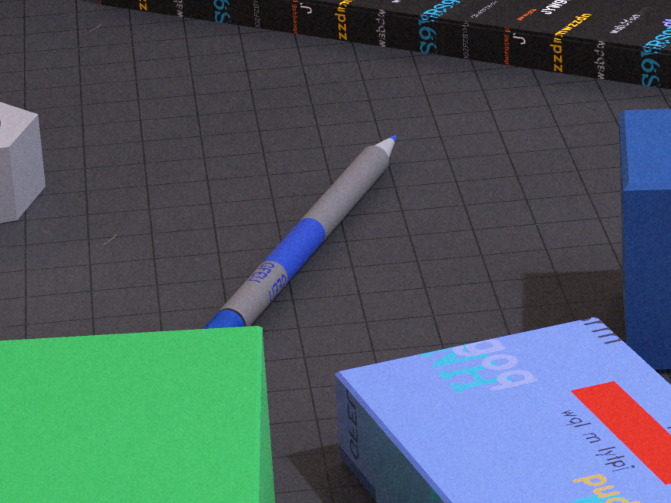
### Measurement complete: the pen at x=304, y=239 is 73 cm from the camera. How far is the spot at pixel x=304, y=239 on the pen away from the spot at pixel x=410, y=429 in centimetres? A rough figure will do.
13

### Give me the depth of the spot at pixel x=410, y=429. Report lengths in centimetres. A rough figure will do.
61

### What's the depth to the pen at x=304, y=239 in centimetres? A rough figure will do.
73

